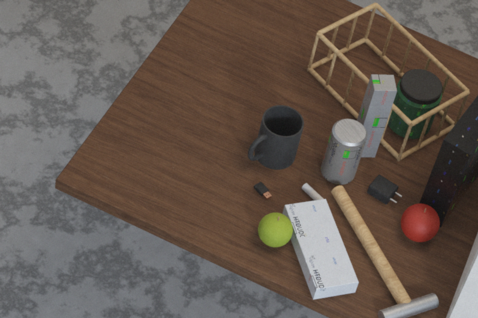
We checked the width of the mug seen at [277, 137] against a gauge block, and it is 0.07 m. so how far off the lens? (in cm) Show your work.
Physical size ≈ 7.0 cm (given)
Edges: (259, 129), (298, 145)
Size in pixels = √((298 - 259)² + (145 - 129)²) = 42 px
Focal length ≈ 1550 px
Distance from the camera = focal length · physical size / size in pixels = 1550 · 7.0 / 42 = 258.3 cm
